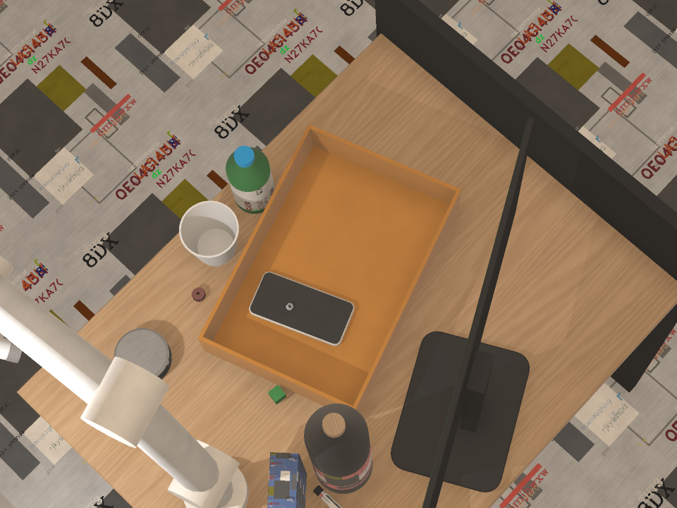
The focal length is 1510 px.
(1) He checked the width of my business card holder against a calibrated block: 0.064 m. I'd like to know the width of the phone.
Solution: The span of the phone from edge to edge is 0.07 m.
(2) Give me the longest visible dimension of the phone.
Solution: The overall length of the phone works out to 0.15 m.
